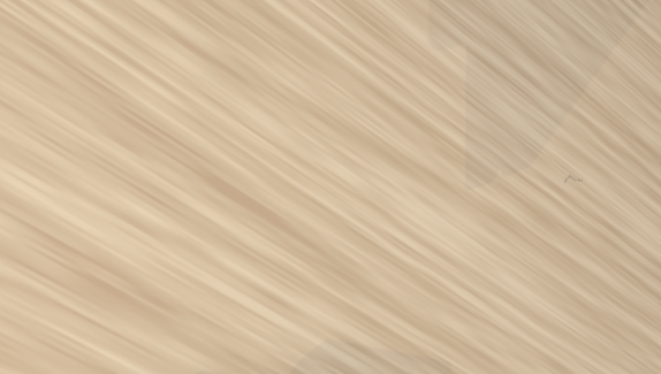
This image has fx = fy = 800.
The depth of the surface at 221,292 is 14.7 centimetres.
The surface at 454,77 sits 17.3 centimetres from the camera.
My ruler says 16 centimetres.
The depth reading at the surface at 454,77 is 16 centimetres.
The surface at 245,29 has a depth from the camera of 14.2 centimetres.
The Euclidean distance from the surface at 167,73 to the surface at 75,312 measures 4.1 centimetres.
